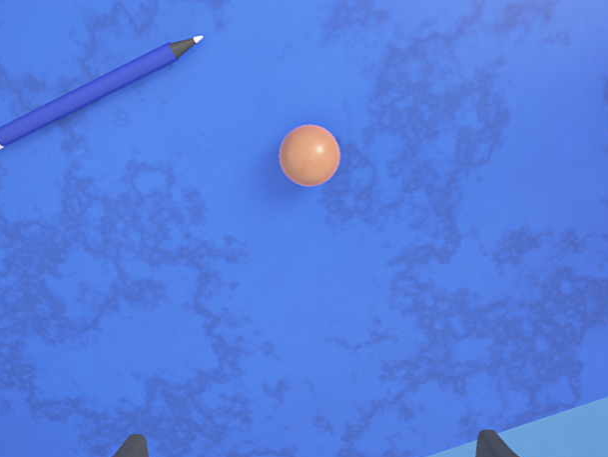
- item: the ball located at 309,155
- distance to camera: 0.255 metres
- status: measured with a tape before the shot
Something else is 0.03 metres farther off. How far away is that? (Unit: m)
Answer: 0.285 metres
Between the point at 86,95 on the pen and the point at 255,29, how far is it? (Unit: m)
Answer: 0.102 metres
